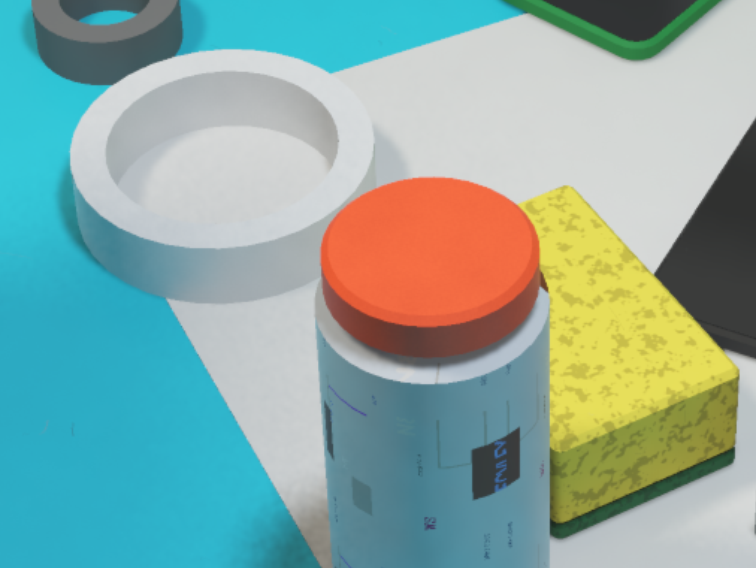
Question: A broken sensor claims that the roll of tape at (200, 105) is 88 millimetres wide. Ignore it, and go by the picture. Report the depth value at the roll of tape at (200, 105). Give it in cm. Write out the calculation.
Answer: Physical size ≈ 9.8 cm
Opposite edges: (72, 176), (375, 176)
Size in pixels = 375 - 72 = 303 px
Focal length ≈ 3170 px
Distance from the camera = focal length · physical size / size in pixels = 3170 · 9.8 / 303 = 102.5 cm
